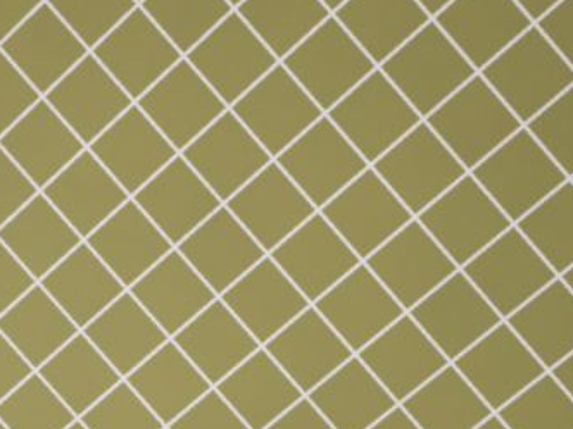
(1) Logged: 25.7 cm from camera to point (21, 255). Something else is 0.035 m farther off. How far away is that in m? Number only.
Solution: 0.292
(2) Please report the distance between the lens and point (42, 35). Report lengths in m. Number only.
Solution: 0.251
